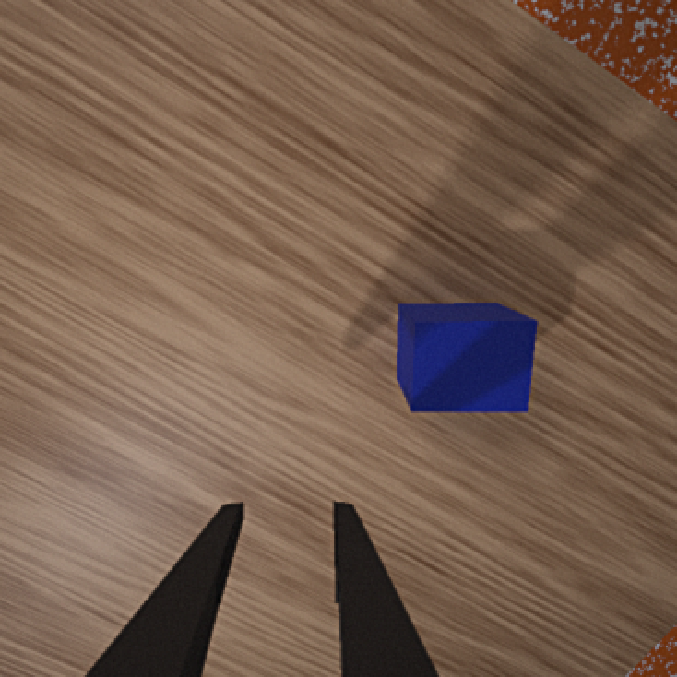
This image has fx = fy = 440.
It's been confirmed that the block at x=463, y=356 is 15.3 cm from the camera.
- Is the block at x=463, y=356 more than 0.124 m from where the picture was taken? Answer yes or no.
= Yes.
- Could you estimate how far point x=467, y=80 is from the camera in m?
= 0.165
